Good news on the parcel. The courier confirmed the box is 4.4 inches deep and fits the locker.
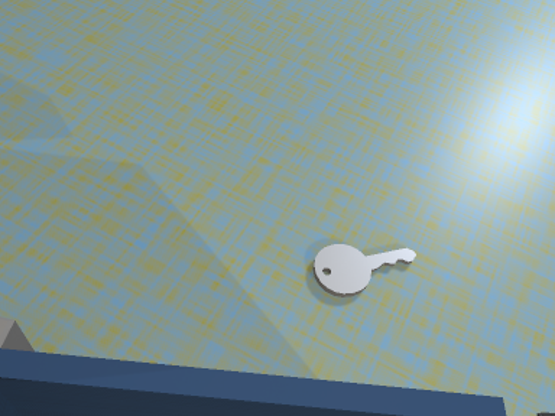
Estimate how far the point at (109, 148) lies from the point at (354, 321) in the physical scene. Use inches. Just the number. 6
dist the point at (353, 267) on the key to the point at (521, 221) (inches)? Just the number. 3.9
